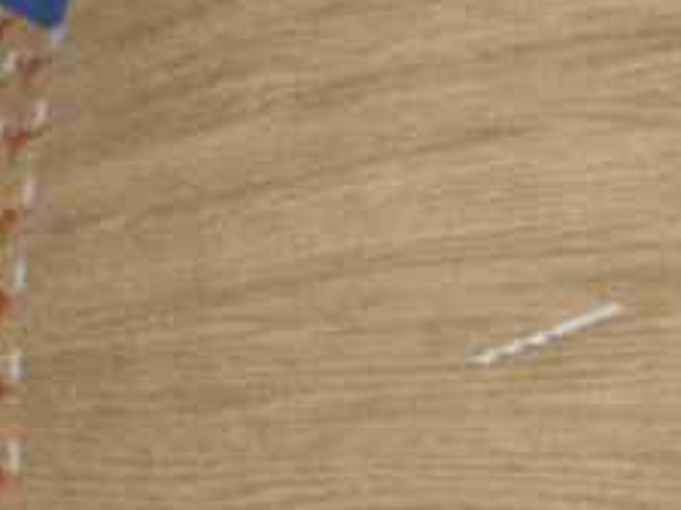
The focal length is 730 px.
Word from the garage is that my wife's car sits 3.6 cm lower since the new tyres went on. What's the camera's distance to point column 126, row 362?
The range from the camera to point column 126, row 362 is 40.8 cm.
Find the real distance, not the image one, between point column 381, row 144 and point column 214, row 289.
The vector from point column 381, row 144 to point column 214, row 289 has a length of 11.5 cm.
